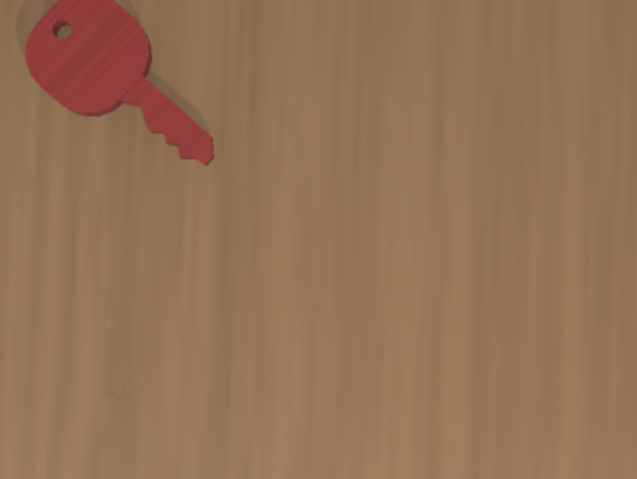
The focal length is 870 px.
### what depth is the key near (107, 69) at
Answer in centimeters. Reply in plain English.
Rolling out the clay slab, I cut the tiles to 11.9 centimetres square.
18.8 centimetres.

